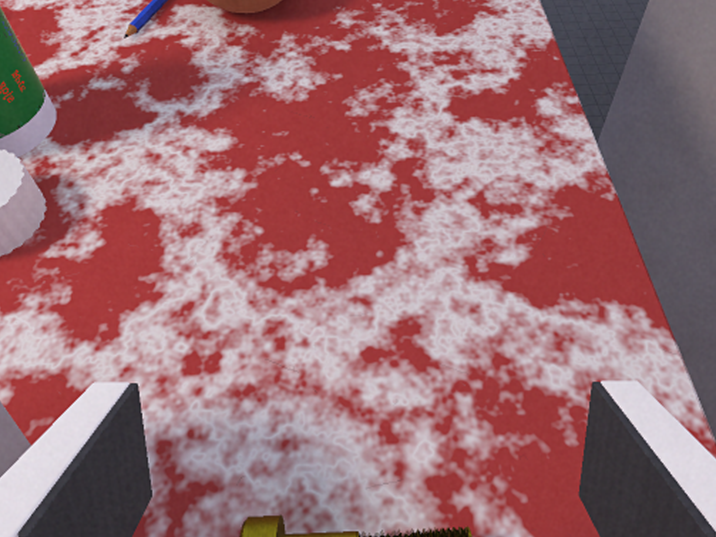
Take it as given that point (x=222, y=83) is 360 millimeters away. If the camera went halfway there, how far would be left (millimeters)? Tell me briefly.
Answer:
It works out to 180 millimeters.
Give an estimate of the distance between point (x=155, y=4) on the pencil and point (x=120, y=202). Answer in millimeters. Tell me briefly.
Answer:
192 millimeters
